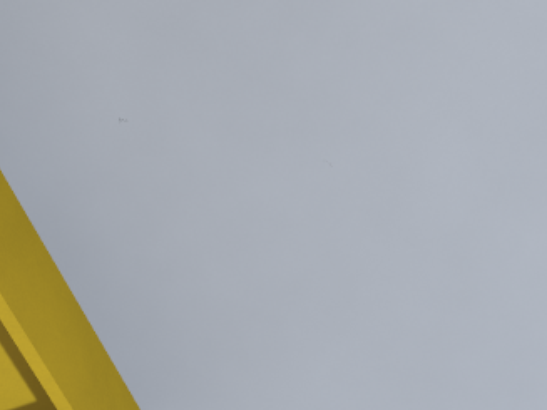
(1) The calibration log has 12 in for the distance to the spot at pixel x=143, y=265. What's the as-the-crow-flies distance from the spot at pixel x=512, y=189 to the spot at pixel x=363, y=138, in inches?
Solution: I get 1.9 in.
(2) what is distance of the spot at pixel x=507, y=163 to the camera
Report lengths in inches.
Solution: It's 11.2 in away.
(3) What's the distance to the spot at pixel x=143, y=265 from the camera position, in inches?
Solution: It's 12 in away.
